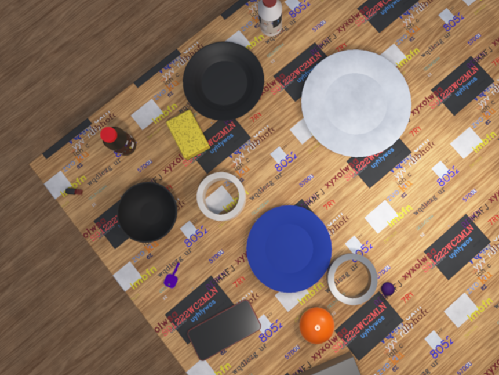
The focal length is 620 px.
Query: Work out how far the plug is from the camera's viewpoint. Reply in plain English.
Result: Relative to the camera, the plug sits at a depth of 1.32m.
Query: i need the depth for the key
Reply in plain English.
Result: In camera coordinates, the key has a depth of 1.29m.
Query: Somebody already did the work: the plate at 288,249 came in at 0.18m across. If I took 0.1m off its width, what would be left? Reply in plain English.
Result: That comes to 0.08m.
